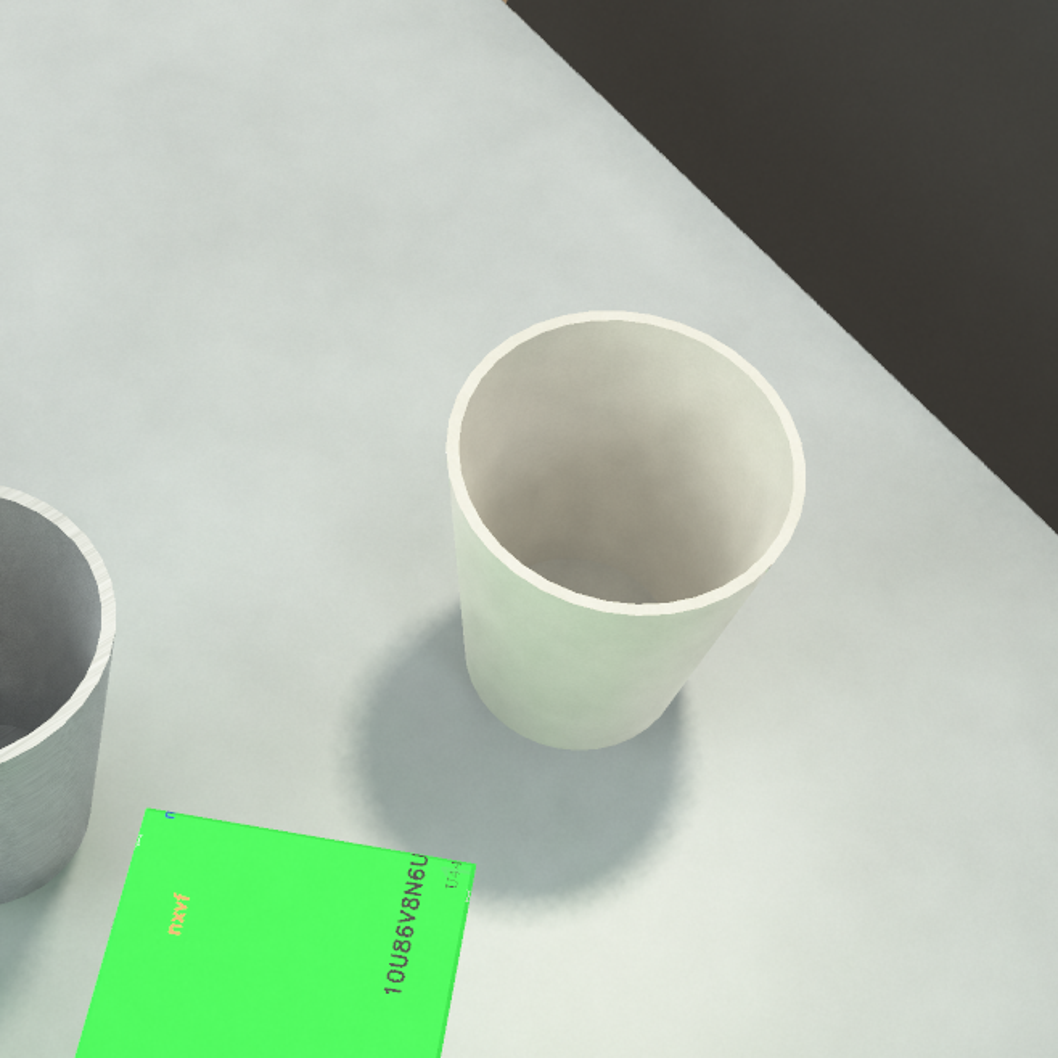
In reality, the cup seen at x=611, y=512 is 84 millimeters wide.
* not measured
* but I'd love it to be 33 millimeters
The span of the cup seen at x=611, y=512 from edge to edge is 84 millimeters.
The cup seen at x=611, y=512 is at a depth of 587 millimeters.
